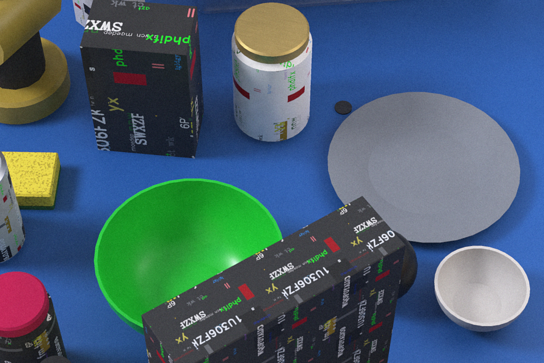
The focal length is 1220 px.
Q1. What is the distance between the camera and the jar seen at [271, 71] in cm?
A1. 122.6

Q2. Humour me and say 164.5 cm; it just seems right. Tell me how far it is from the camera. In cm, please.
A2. 122.6

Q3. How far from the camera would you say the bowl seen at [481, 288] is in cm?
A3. 120.2

